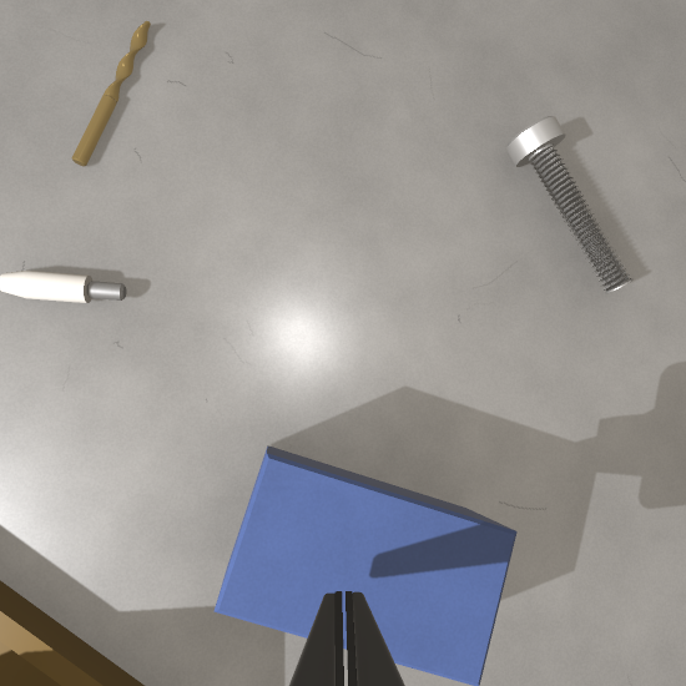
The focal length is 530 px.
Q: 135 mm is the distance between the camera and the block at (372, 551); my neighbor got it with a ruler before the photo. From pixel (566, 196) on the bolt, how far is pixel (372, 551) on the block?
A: 137 mm
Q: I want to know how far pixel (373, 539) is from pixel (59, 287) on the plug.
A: 120 mm
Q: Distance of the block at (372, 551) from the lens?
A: 135 mm
